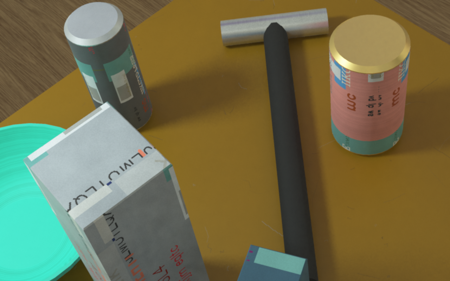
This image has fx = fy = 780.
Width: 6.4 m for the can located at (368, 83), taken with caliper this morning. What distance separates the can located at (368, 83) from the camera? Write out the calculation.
6.4 m can't be right, so I'll go by the picture.
True size ≈ 6.4 cm
Endpoints: (330, 85), (406, 85)
Size in pixels = 406 − 330 = 76 px
Distance = focal length × true size / size in pixels = 780 × 6.4 / 76 = 65.7 cm
